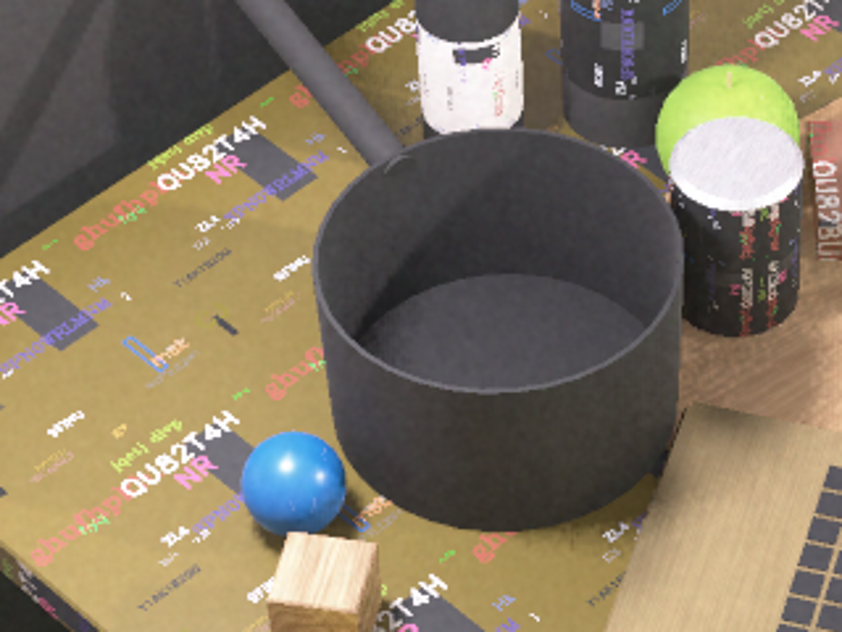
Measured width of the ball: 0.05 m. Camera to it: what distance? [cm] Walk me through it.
Real size ≈ 5.0 cm (as stated)
Edge pixels: (243, 484), (346, 484)
Size in pixels = 346 - 243 = 103 px
Focal length ≈ 3640 px
Depth = focal length · real size / size in pixels = 3640 · 5.0 / 103 = 176.7 cm
